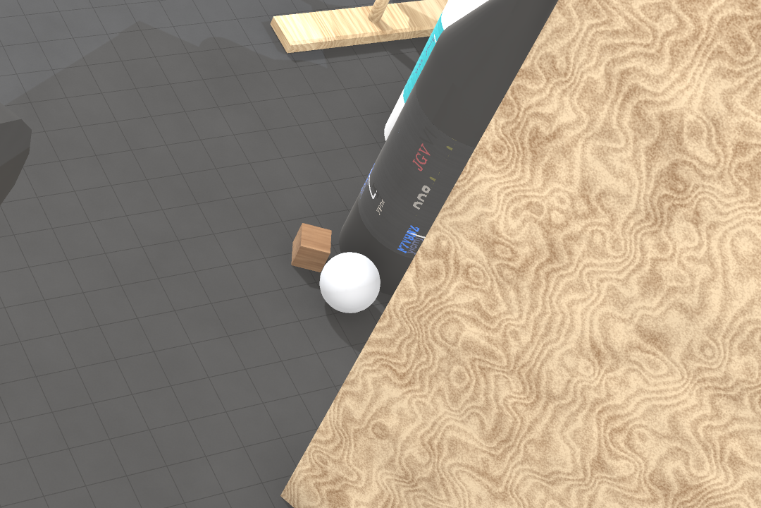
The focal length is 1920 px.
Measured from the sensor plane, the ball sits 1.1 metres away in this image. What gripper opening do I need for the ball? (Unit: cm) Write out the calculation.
Depth = 110.0 cm (from the question)
Opposite edges: (328, 261), (371, 303)
Apparent span = sqrt((371 - 328)^2 + (303 - 261)^2) = 60 px
Physical span = depth * apparent span / focal length = 110.0 * 60 / 1920 = 3.4 cm
